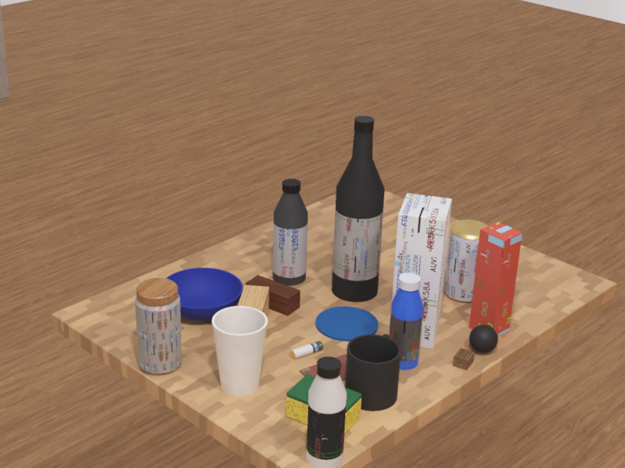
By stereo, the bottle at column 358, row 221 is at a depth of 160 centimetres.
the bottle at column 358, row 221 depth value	160 centimetres
